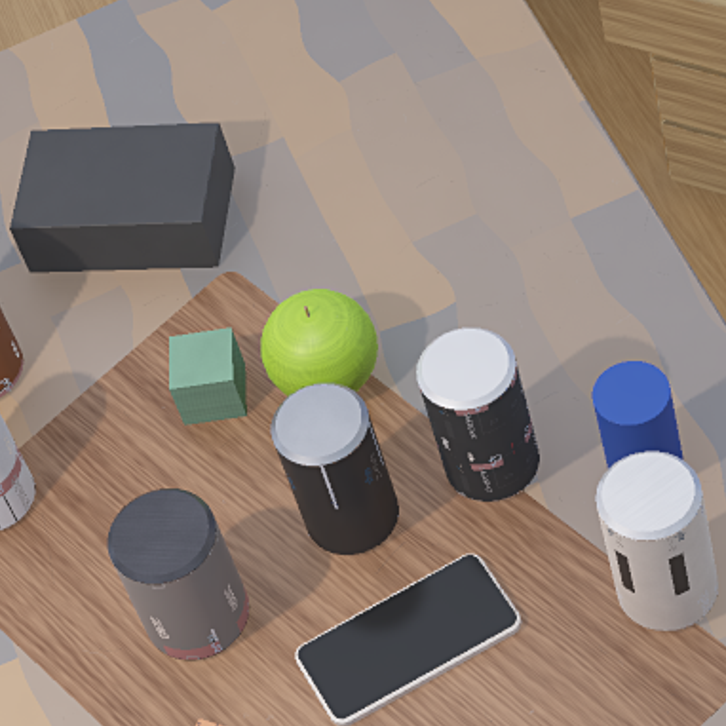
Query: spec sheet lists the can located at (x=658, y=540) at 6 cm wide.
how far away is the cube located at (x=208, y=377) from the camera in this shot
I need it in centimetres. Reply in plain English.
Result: Relative to the camera, the cube located at (x=208, y=377) sits at a depth of 195 cm.
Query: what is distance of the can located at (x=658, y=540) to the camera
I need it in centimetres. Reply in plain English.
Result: Along the camera's viewing axis, the can located at (x=658, y=540) is 171 cm out.
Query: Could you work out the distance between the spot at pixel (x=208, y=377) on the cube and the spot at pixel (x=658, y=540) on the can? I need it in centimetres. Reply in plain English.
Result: The 3D distance between the spot at pixel (x=208, y=377) on the cube and the spot at pixel (x=658, y=540) on the can comes to 37 cm.
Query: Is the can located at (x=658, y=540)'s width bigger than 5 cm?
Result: Yes.
